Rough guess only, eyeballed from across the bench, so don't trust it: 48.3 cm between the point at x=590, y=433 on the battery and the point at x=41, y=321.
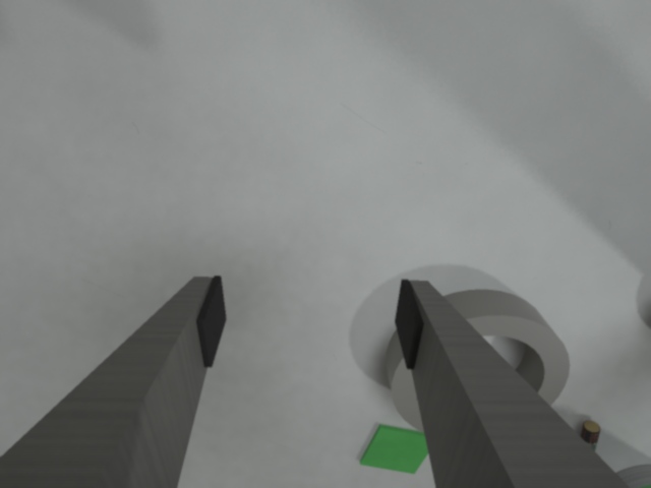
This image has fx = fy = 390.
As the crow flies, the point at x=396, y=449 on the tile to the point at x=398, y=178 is 21.4 cm.
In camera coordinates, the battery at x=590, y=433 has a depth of 27.5 cm.
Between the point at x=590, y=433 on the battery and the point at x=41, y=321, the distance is 37.5 cm.
